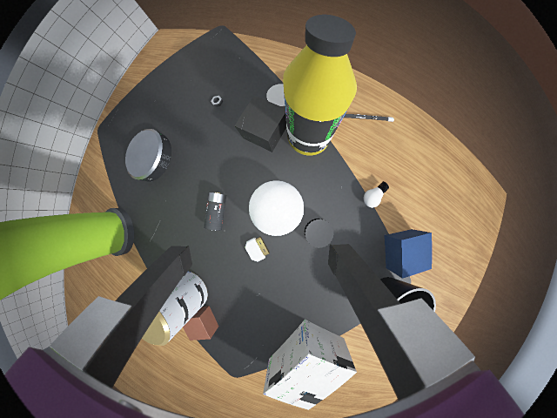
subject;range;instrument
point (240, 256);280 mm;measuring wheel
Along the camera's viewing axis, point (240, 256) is 280 mm out.
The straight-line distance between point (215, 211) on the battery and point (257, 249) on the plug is 76 mm.
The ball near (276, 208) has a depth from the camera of 209 mm.
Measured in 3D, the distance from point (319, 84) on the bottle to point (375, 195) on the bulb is 174 mm.
